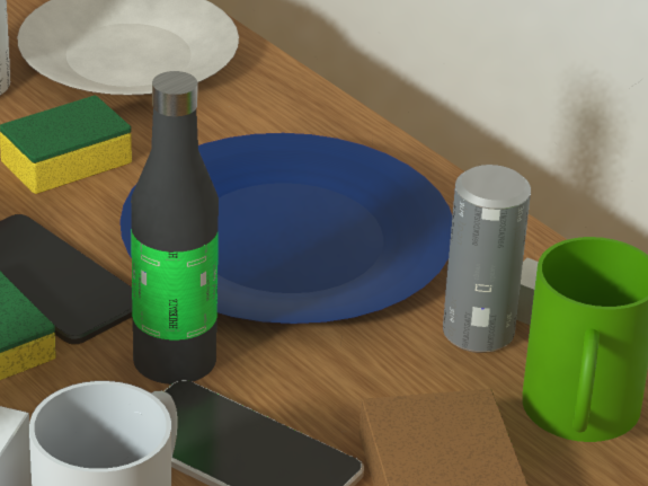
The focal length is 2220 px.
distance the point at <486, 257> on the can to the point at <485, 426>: 0.13m.
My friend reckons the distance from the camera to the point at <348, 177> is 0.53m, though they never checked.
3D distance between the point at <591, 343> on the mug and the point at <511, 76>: 0.52m.
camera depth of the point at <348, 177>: 1.79m.
